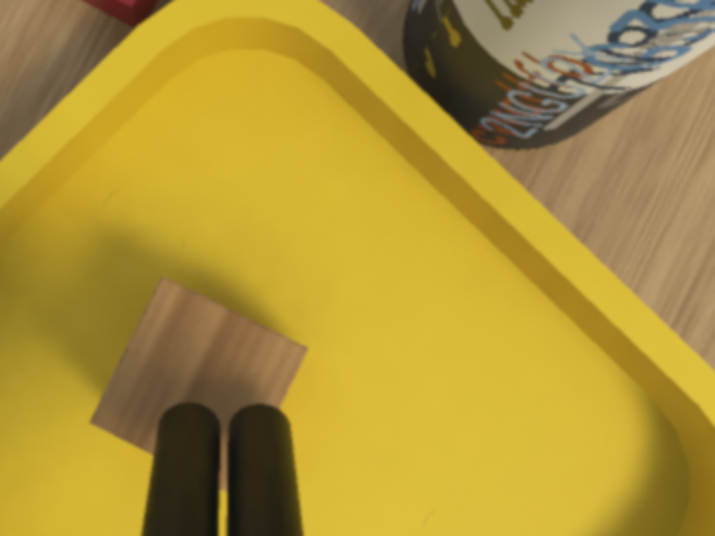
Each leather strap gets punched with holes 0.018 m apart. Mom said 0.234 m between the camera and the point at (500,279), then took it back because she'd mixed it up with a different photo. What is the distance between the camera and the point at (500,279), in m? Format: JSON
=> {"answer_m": 0.218}
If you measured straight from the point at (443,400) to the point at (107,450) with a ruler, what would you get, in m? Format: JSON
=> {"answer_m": 0.079}
